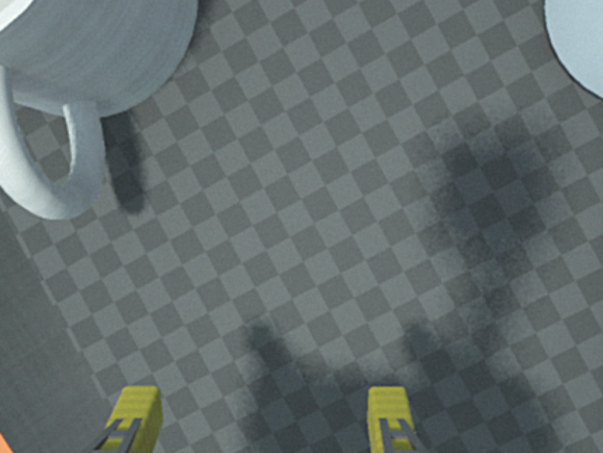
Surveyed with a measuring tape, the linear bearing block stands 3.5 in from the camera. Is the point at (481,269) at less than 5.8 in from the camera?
Nope
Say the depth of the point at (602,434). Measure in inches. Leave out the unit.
7.8
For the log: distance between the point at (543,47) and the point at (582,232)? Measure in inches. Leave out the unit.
2.4
